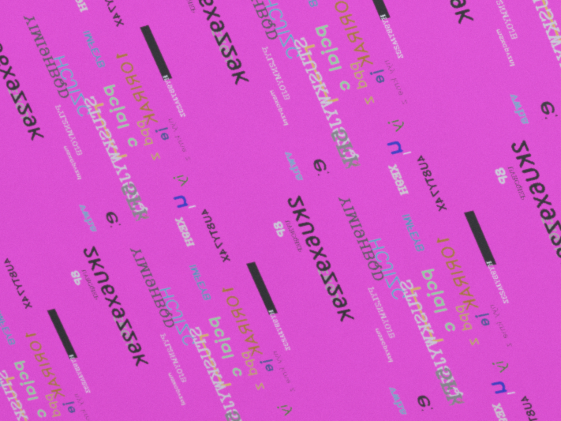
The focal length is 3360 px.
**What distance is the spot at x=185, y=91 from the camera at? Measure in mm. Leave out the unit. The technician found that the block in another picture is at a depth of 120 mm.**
837

